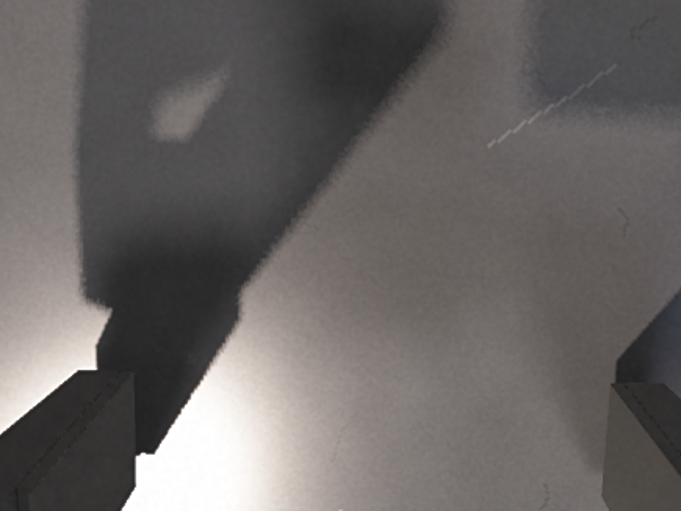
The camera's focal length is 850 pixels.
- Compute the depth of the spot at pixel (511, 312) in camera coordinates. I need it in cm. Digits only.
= 13.8
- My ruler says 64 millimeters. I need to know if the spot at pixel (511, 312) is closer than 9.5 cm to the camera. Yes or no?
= yes
